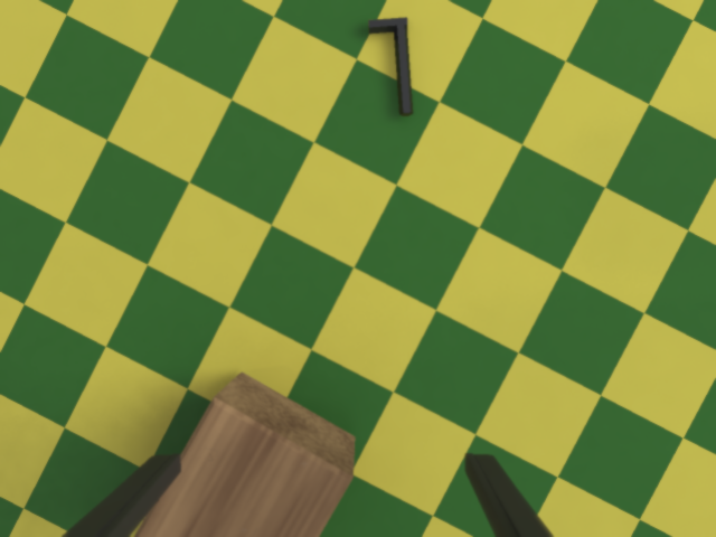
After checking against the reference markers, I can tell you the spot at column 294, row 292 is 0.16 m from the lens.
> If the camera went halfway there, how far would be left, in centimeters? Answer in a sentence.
It works out to 8 centimetres.
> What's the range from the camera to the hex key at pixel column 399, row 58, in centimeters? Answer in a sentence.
That's 15.4 centimetres.
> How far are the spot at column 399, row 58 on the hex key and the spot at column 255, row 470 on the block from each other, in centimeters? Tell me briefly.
13.6 centimetres
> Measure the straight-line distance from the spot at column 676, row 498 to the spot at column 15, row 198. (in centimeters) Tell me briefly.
25.3 centimetres
